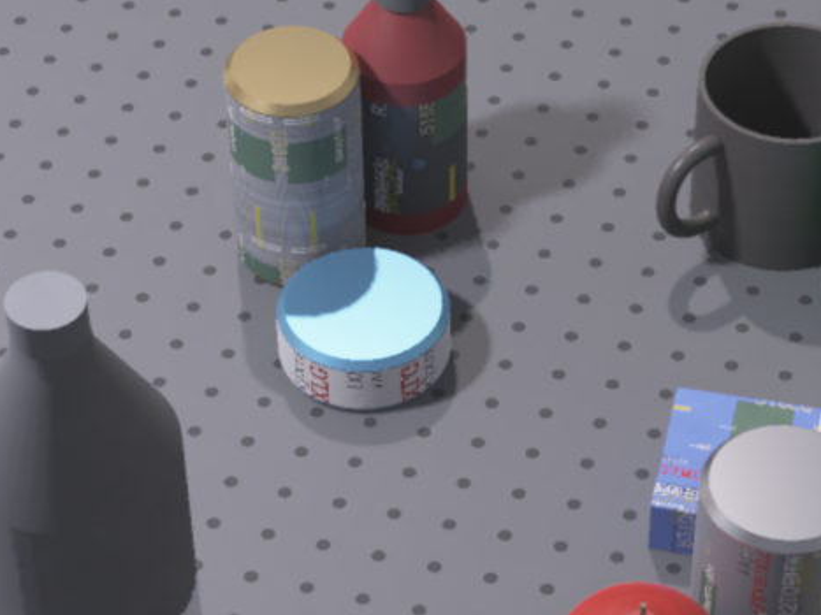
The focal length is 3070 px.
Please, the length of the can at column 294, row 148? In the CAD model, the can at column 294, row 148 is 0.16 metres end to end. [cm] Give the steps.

Physical size ~ 16.0 cm, as given
Answer: 16.0 cm
